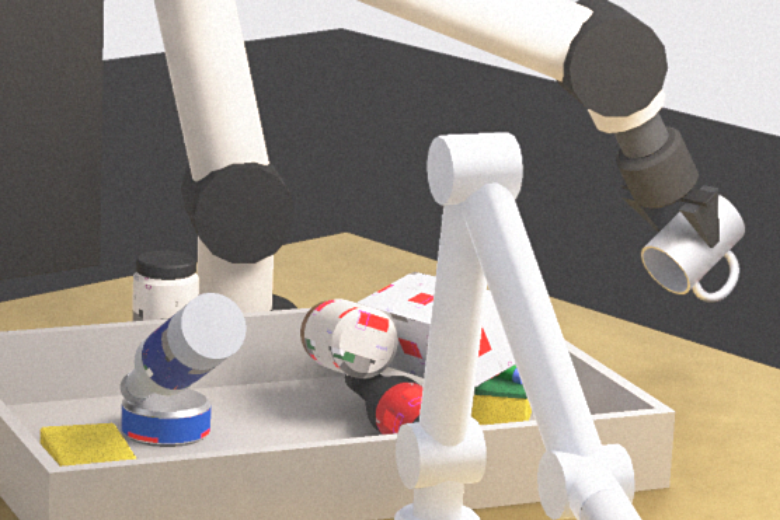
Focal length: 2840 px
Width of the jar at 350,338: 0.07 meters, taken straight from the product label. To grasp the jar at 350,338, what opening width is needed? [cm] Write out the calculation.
Actual size = 7.0 cm, as given
Answer: 7.0 cm
